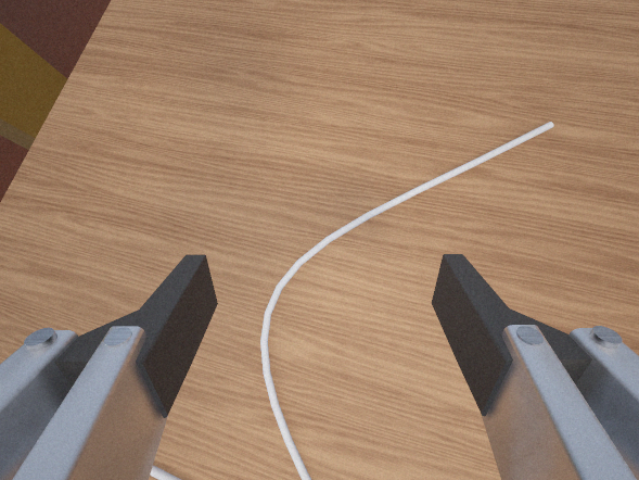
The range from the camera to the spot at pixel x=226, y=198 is 20.9 cm.
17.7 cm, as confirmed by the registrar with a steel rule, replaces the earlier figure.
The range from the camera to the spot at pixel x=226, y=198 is 17.7 cm.
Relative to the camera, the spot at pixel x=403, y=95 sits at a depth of 18 cm.
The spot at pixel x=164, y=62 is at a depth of 21.1 cm.
